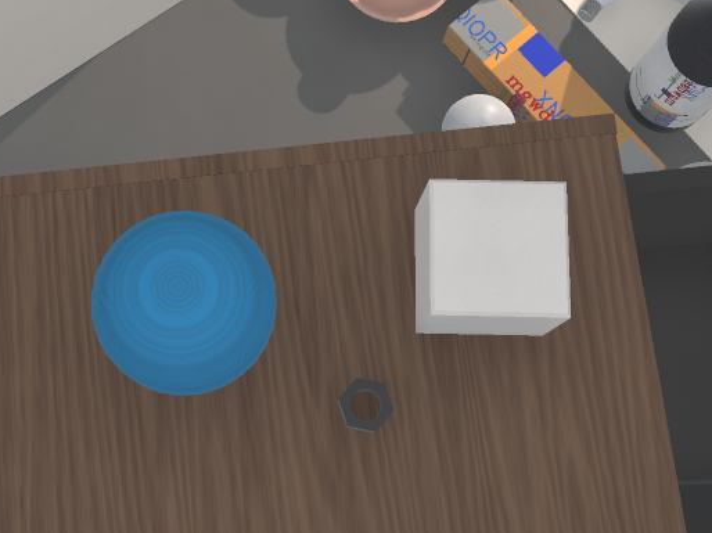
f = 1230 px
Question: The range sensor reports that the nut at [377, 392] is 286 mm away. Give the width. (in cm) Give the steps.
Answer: Distance = 28.6 cm (as stated)
Edge pixels: (338, 400), (392, 410)
Size in the image = sqrt((392 - 338)^2 + (410 - 400)^2) = 55 px
Actual size = distance * size in the image / focal length = 28.6 * 55 / 1230 = 1.3 cm
